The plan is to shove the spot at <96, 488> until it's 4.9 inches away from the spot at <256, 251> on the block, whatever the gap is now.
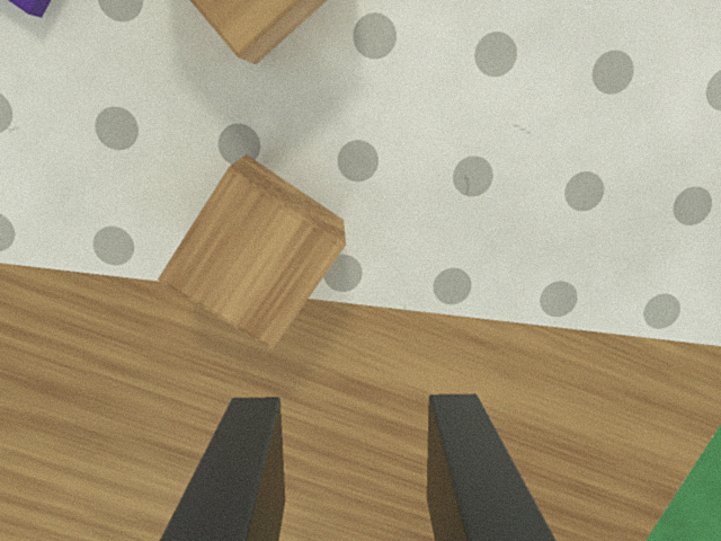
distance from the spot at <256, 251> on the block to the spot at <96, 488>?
The distance from the spot at <256, 251> on the block to the spot at <96, 488> is 4.6 inches.
